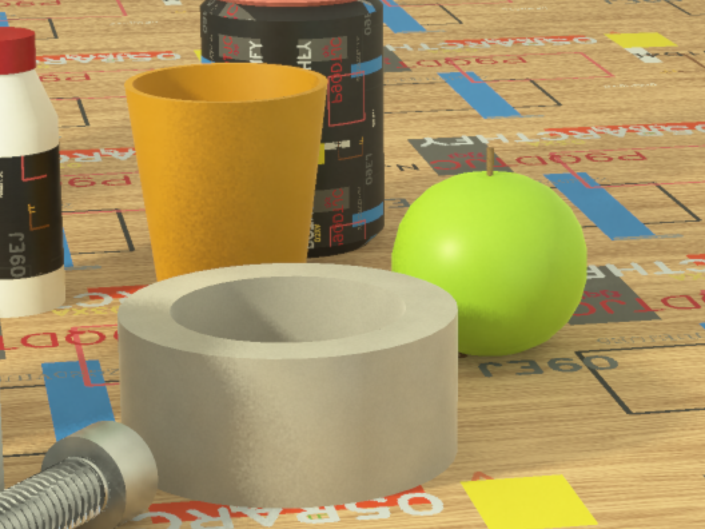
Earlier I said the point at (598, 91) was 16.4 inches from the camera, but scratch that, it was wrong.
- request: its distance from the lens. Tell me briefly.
Close to 55.3 inches.
